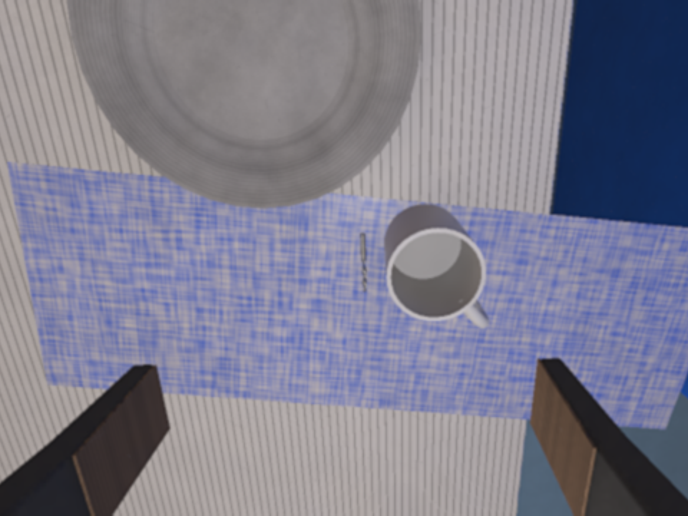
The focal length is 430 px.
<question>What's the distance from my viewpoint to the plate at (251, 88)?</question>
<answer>That's 33.2 centimetres.</answer>
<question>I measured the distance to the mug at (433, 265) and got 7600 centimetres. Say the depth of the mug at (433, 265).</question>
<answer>7600 centimetres can't be right. It looks like about 36.8 centimetres.</answer>
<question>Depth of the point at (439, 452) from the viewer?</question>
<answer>Roughly 44 centimetres.</answer>
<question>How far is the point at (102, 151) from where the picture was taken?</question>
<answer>It's roughly 36.1 centimetres from the lens.</answer>
